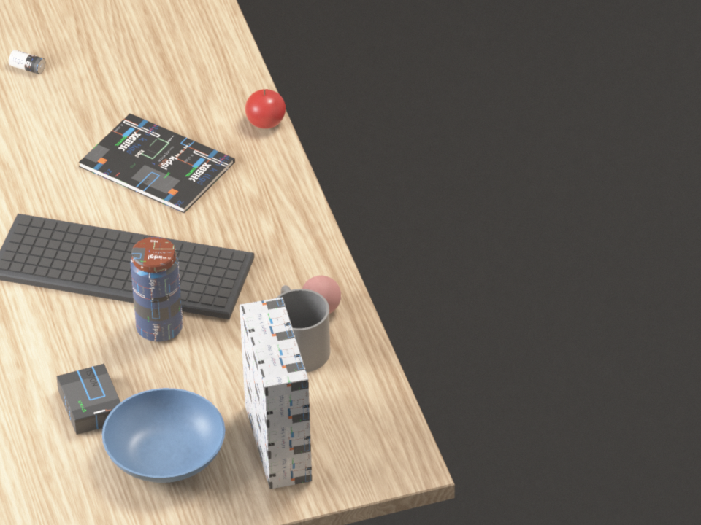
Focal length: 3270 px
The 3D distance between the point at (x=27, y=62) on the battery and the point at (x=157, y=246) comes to 2ft.
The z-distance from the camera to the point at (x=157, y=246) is 15ft.
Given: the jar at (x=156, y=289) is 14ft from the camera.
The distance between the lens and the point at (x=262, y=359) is 13ft.
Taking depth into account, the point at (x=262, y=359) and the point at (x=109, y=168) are 2ft apart.
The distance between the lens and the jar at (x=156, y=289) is 14ft.
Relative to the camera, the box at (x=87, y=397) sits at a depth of 14ft.
